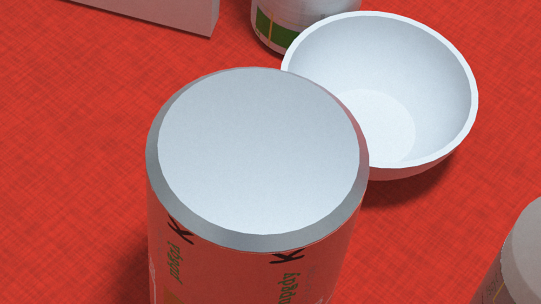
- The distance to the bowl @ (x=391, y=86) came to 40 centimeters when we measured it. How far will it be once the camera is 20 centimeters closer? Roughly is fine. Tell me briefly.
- That would be 20 centimeters.
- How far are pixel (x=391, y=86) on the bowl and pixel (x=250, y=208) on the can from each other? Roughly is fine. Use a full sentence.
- The straight-line distance between pixel (x=391, y=86) on the bowl and pixel (x=250, y=208) on the can is 16 centimeters.
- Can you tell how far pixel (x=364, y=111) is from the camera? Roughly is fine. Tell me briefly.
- The camera sees pixel (x=364, y=111) at a depth of 39 centimeters.
